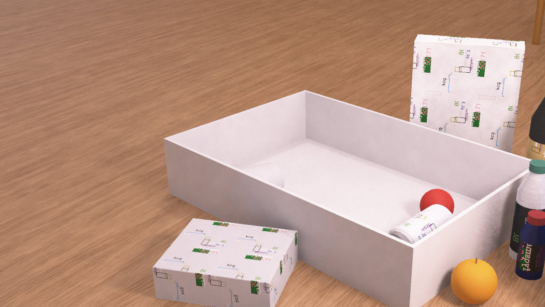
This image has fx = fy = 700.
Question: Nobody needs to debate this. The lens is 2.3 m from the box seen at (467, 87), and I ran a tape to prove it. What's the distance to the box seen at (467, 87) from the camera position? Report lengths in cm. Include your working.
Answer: Depth ~ 230.0 cm (from the question)
There's nothing to calculate: the depth is 230.0 cm.
